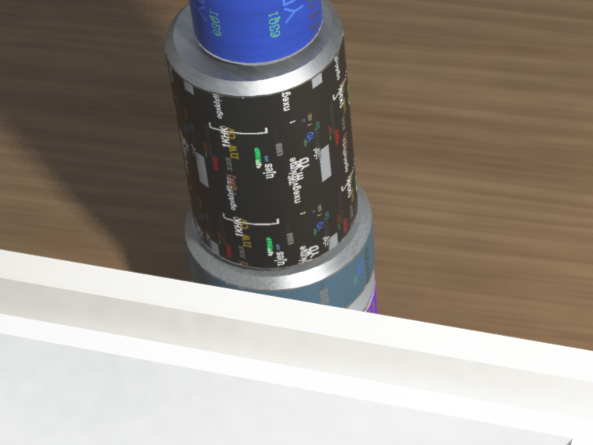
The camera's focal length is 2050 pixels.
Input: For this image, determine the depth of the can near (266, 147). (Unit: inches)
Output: 33.1 inches
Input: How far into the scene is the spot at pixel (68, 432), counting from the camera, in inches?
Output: 28.1 inches
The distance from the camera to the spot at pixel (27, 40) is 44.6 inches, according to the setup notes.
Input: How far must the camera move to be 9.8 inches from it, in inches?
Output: 34.8 inches
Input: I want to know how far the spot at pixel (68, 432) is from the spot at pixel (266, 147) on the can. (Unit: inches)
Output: 7 inches
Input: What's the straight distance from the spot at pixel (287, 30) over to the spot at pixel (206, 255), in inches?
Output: 5.4 inches
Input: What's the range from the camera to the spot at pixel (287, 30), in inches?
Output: 32 inches
